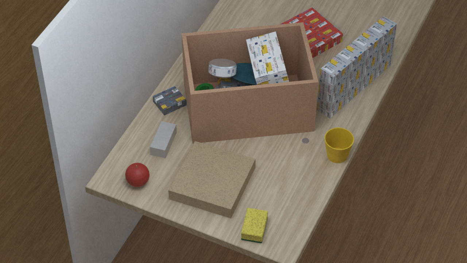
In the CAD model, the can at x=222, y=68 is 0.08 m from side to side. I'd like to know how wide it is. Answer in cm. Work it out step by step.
Actual size = 8.0 cm (from the question)
No estimate is needed, so the answer is 8.0 cm.
